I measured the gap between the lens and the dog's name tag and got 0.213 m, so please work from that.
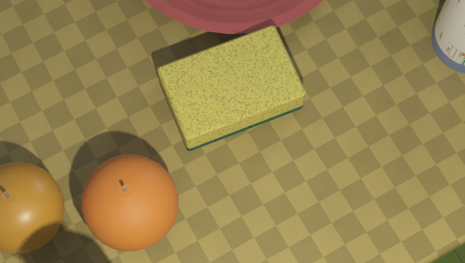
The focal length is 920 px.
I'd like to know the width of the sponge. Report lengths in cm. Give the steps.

Distance from the camera ~ 76.0 cm
Opposite edges: (216, 45), (248, 128)
Apparent size = sqrt((248 - 216)**2 + (128 - 45)**2) = 89 px
Real size = distance from the camera * apparent size / focal length = 76.0 * 89 / 920 = 7.4 cm
